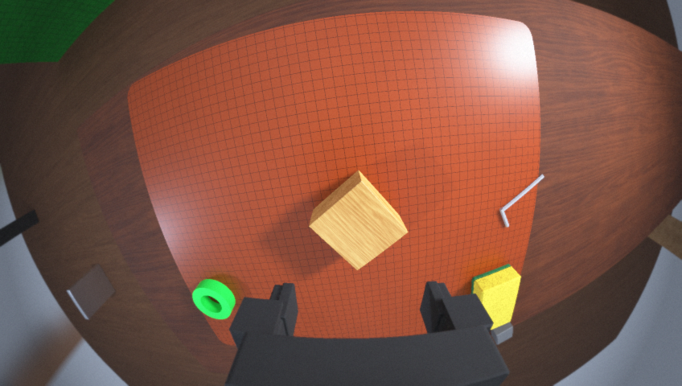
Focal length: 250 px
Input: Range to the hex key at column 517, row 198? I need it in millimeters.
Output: 242 millimeters
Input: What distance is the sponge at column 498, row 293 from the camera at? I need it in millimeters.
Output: 253 millimeters
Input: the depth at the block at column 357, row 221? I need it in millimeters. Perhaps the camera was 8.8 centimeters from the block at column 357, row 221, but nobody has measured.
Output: 213 millimeters
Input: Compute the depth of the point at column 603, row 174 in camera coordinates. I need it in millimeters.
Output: 235 millimeters
